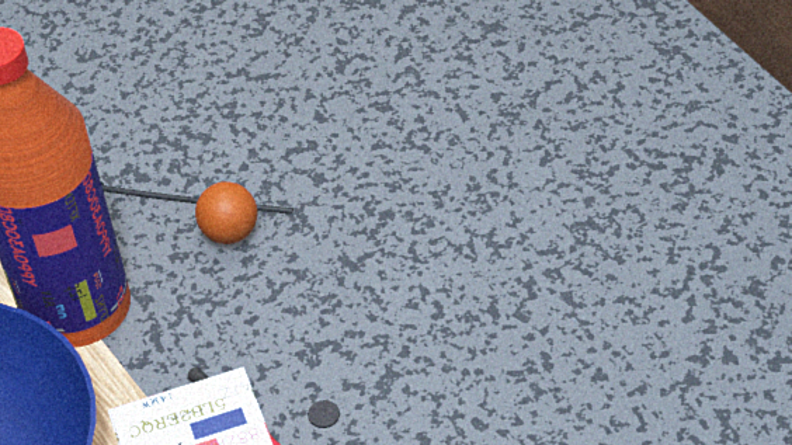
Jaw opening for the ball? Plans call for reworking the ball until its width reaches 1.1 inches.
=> roughly 1.5 inches
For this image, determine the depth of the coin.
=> roughly 36.8 inches
